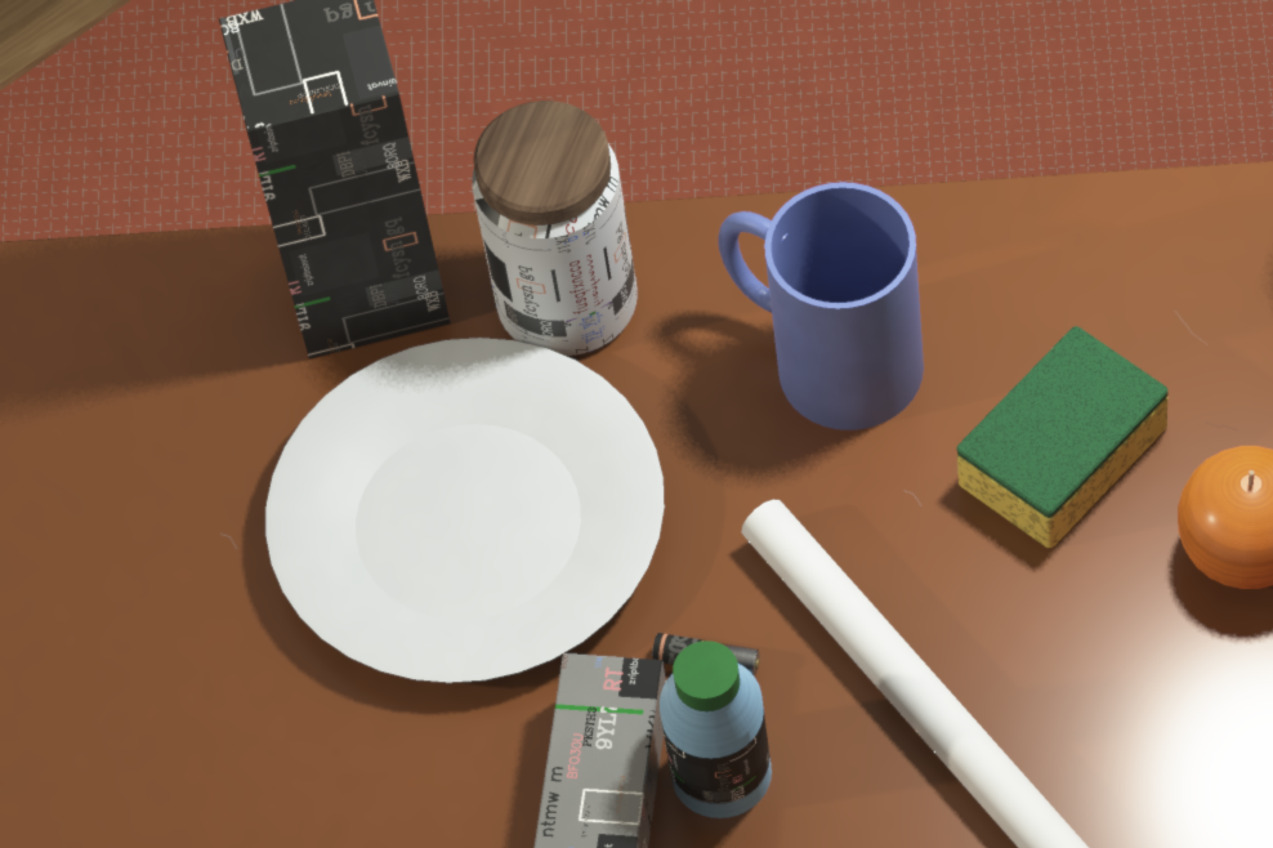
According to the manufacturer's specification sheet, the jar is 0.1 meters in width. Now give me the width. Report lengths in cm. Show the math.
True size = 10.0 cm (from the question)
There's nothing to calculate: the width is 10.0 cm.
